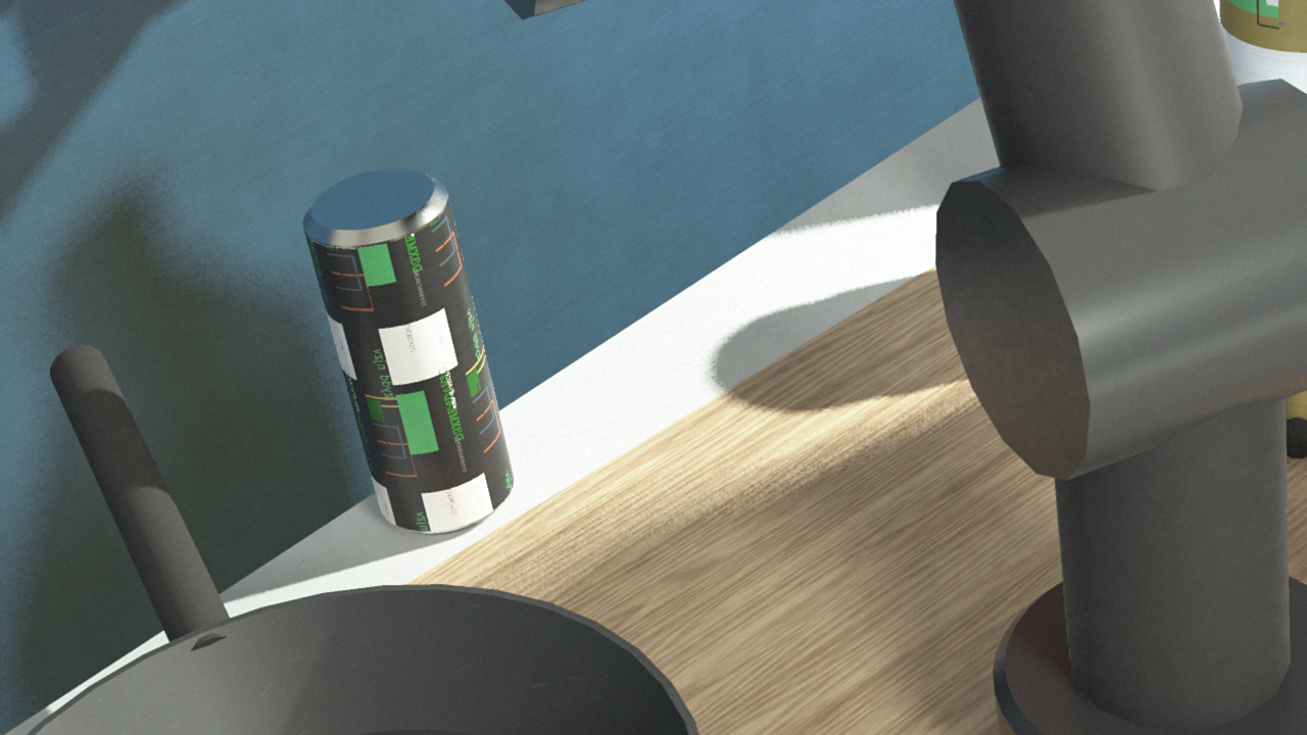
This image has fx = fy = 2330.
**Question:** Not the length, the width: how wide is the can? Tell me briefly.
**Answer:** I'd estimate 5.2 cm.

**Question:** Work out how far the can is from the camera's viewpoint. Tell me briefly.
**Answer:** Around 83.7 cm.

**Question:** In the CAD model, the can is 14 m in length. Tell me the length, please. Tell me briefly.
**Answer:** Roughly 14 cm. The 14 m figure must have the wrong number or unit.

